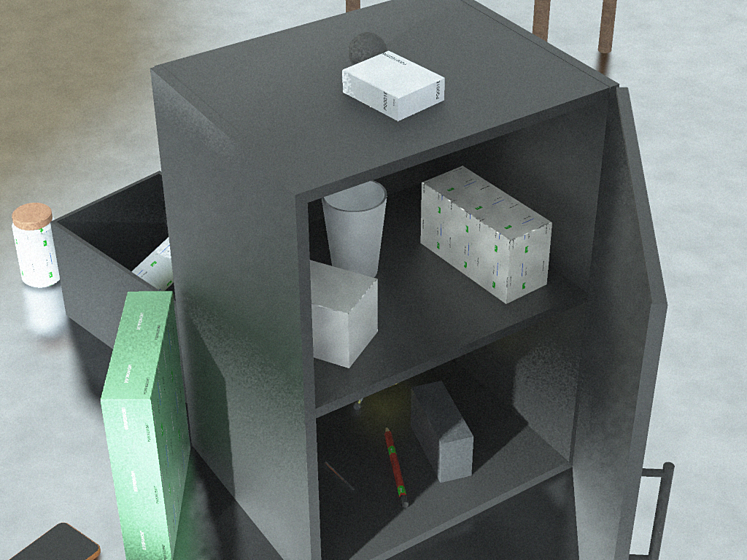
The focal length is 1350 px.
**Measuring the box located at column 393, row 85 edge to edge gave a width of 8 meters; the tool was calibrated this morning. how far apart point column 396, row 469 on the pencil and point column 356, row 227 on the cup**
It's about 0.36 meters.

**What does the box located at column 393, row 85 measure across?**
Roughly 0.1 meters. The 8 meters figure must have the wrong number or unit.

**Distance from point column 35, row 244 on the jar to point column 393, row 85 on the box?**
They're about 0.87 meters apart.

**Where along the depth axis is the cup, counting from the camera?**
Looks like 1.57 meters.

